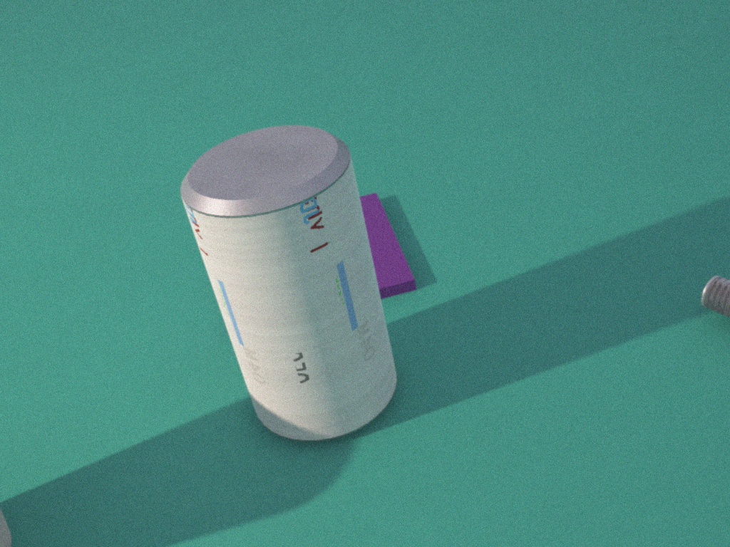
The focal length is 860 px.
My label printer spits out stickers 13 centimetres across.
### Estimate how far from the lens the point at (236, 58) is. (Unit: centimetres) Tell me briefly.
Relative to the camera, the point at (236, 58) sits at a depth of 78.9 centimetres.

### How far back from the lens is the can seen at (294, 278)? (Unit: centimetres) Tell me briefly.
Seen from the camera, the can seen at (294, 278) lies at a depth of 31.6 centimetres.

